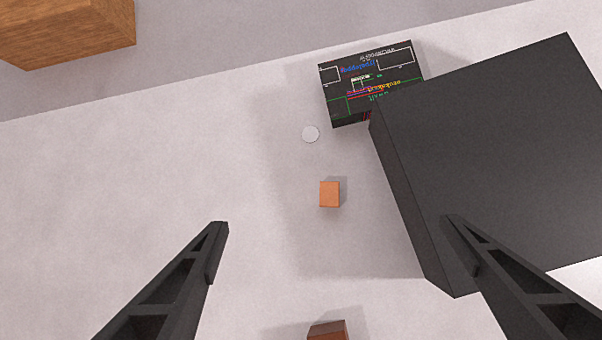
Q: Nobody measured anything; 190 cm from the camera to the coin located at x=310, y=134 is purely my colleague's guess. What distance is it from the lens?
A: 37.5 cm from the camera.
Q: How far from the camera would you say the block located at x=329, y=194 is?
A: The block located at x=329, y=194 sits about 34.4 cm away.
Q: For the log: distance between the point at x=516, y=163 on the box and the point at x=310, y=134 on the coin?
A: Roughly 20.7 cm in a straight line.
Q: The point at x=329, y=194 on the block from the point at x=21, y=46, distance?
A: Somewhere around 183.7 cm.
